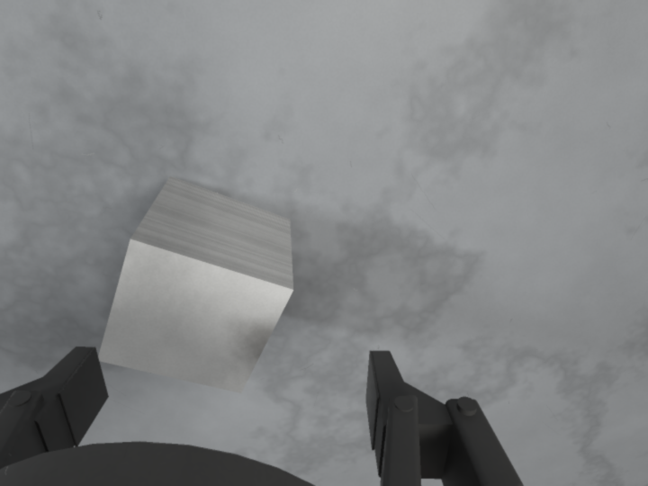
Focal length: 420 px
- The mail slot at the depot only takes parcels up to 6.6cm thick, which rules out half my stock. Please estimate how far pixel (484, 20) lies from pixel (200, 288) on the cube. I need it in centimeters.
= 14.7
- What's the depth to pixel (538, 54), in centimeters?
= 16.9
